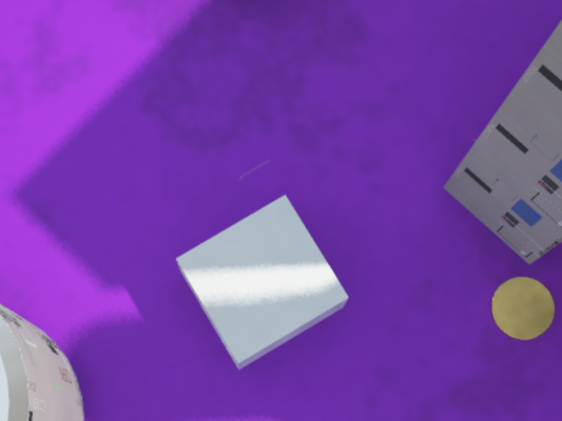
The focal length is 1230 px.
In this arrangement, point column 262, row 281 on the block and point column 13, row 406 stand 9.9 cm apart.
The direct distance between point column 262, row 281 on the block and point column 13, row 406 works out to 9.9 cm.
